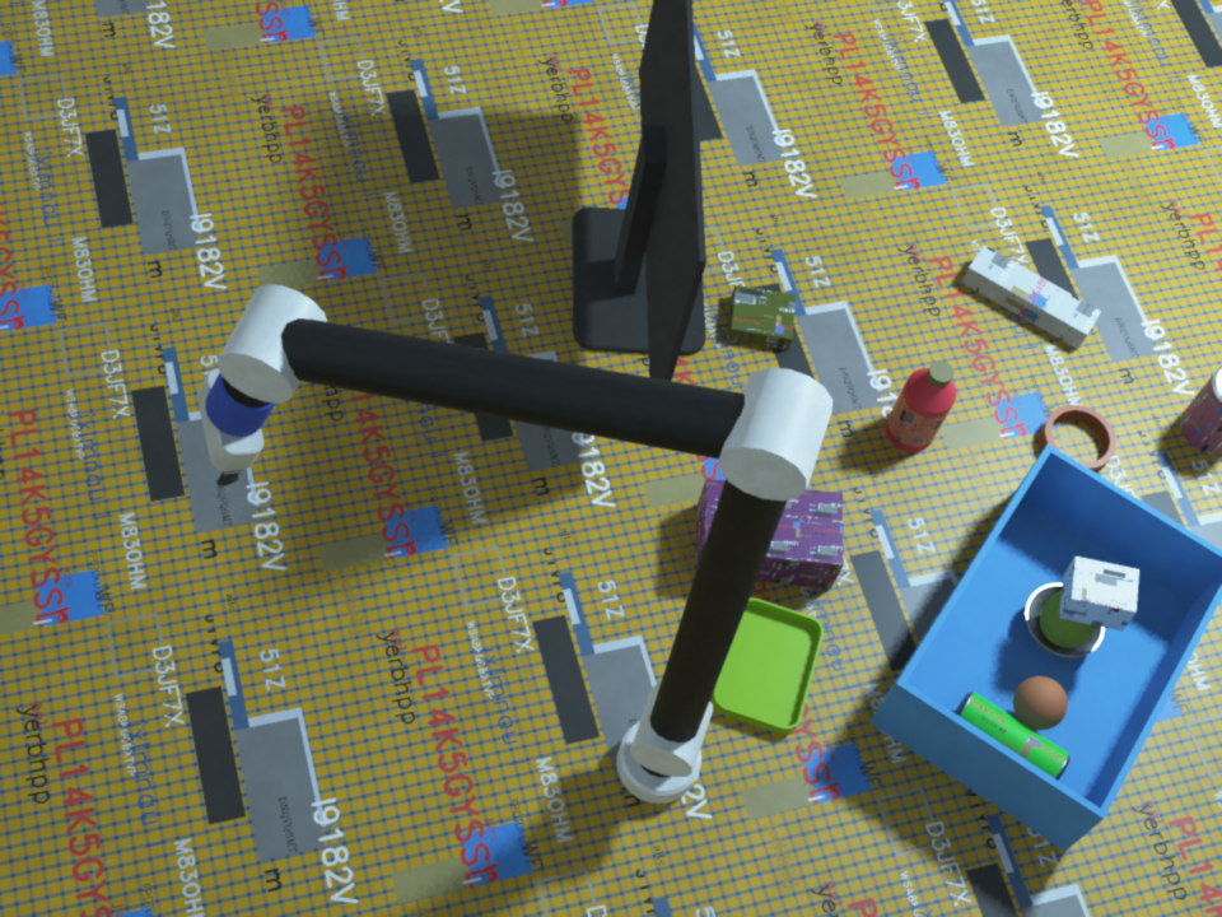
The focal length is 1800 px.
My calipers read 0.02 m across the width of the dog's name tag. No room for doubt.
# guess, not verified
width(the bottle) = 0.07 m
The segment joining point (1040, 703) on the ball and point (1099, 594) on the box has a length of 0.14 m.
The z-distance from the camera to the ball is 2.03 m.
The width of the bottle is 0.06 m.
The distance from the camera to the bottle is 2.17 m.
